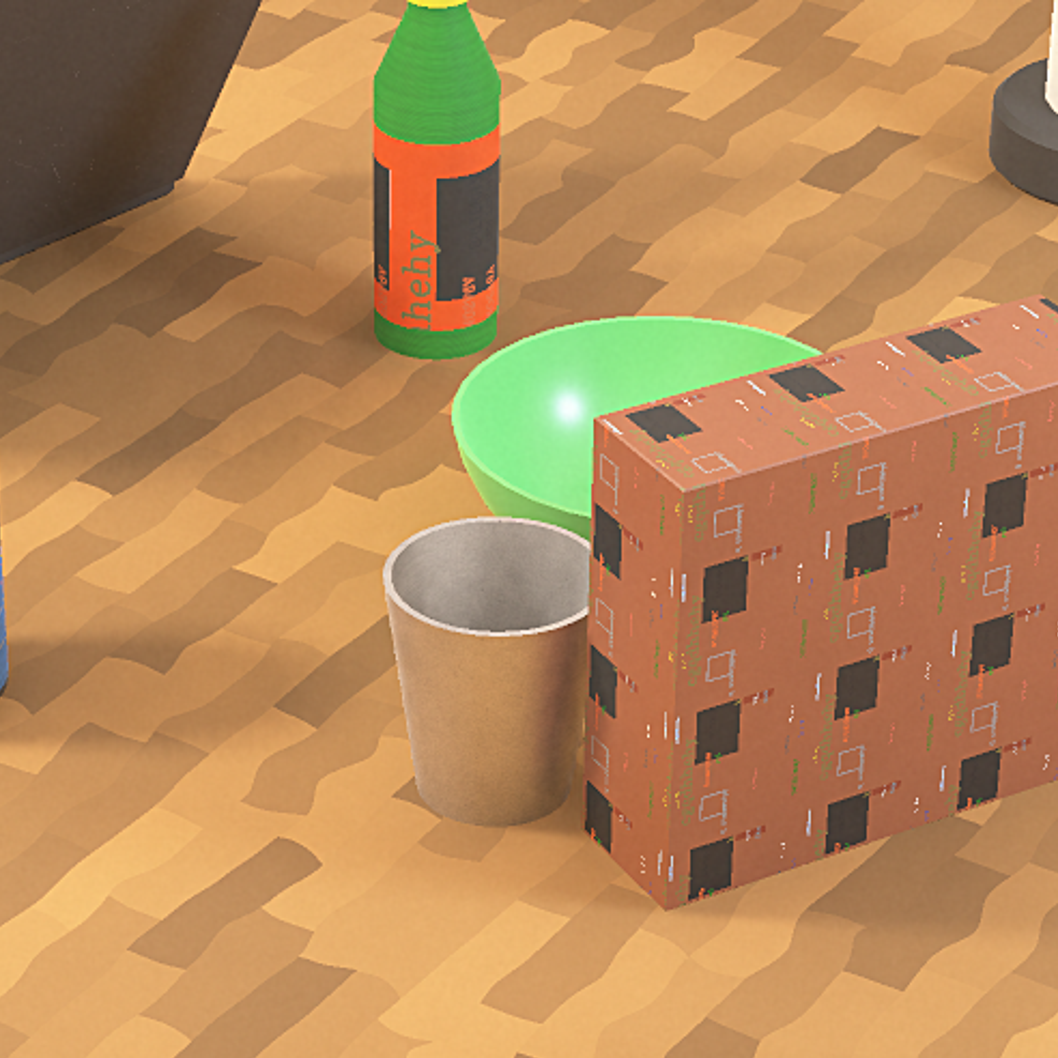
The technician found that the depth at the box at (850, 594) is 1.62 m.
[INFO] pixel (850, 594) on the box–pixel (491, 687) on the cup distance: 0.15 m
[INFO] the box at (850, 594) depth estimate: 1.62 m
